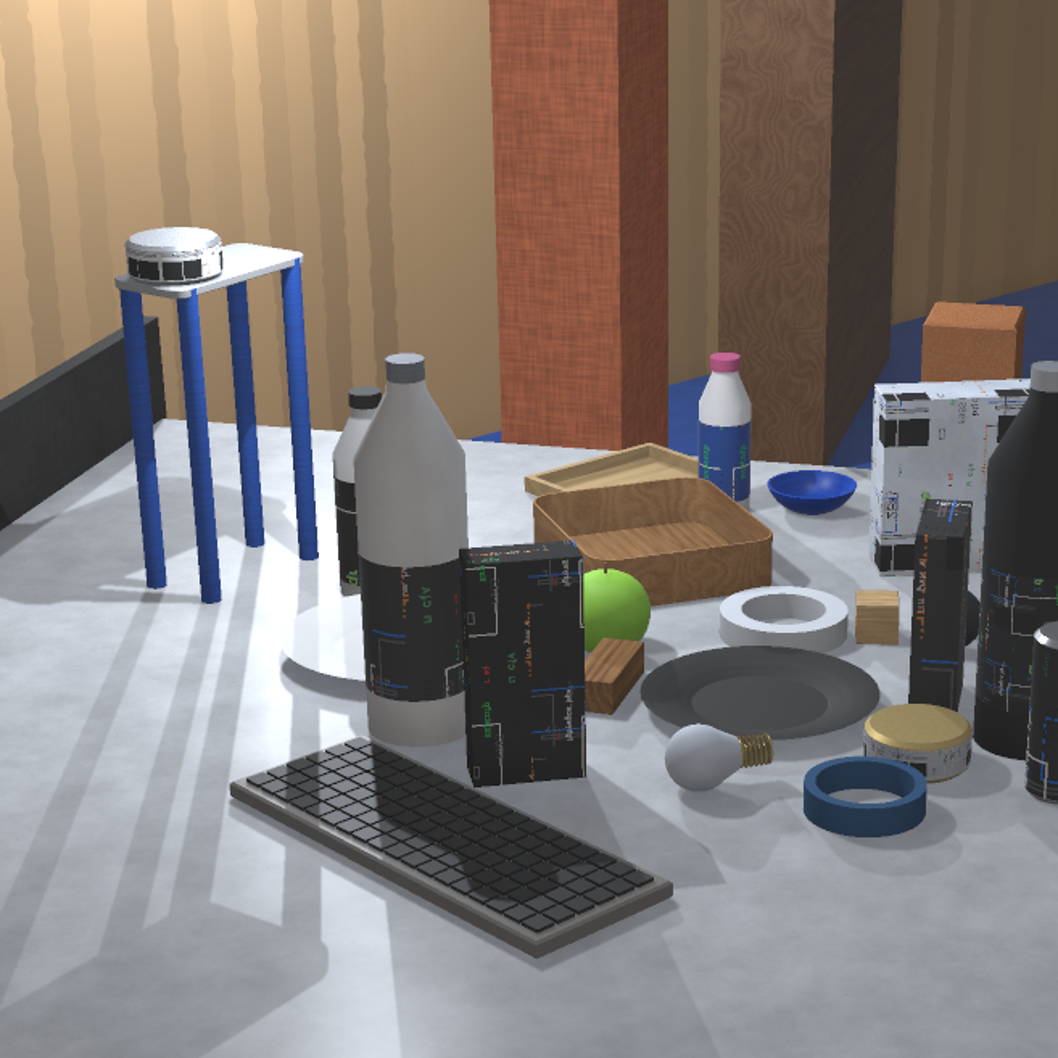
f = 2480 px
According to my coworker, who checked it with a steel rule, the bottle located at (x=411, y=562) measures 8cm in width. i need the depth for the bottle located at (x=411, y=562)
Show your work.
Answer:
Actual size = 8.0 cm (as stated)
Endpoints: (360, 552), (467, 547)
Size in pixels = √((467 - 360)² + (552 - 547)²) = 107 px
Depth = focal length × actual size / size in pixels = 2480 × 8.0 / 107 = 185.4 cm
